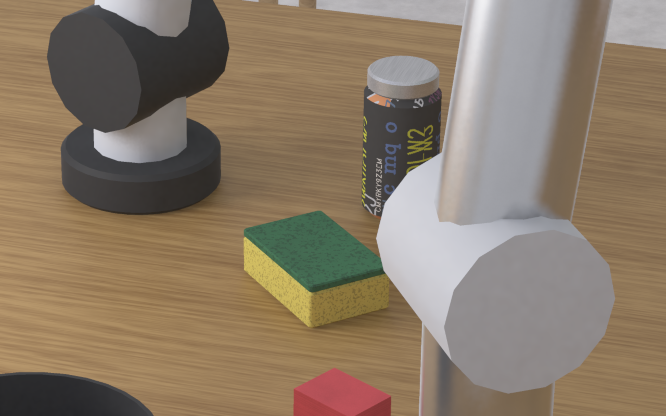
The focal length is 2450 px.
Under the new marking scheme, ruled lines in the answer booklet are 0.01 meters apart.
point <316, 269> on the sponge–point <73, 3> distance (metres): 0.65
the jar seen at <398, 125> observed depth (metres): 1.9
